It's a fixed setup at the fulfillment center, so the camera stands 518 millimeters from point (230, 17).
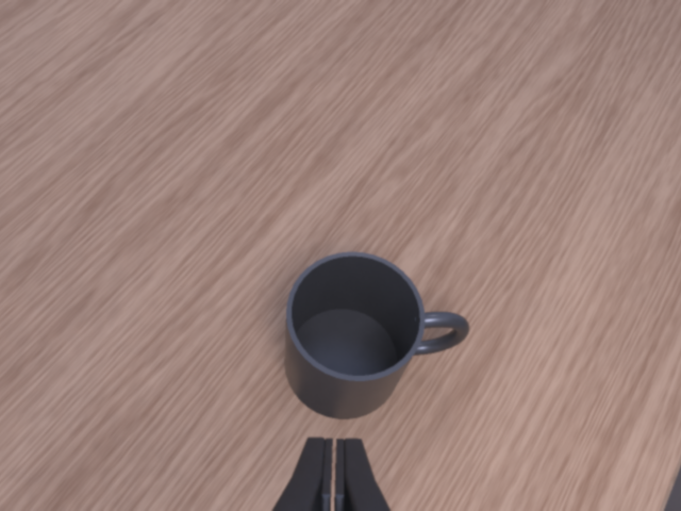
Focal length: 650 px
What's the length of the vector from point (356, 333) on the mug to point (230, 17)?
285 millimeters
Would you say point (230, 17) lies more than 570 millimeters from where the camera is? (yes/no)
No
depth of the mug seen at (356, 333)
396 millimeters from the camera.
